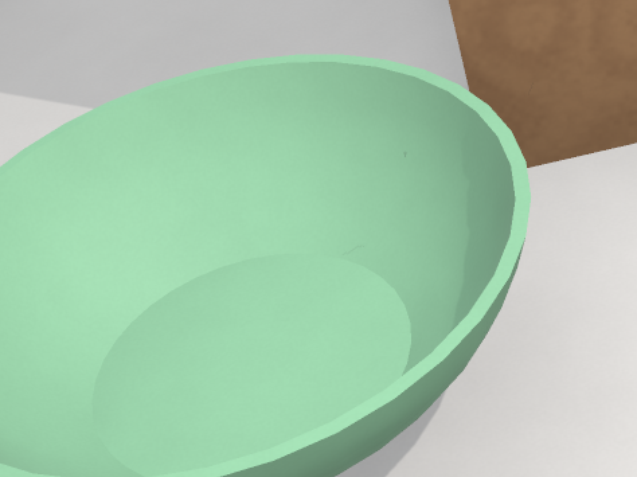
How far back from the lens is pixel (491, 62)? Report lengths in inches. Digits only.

13.7

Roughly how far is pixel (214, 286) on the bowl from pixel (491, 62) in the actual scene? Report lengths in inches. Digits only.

3.1

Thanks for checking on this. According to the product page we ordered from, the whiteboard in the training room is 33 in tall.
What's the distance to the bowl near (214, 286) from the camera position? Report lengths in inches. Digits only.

13.9

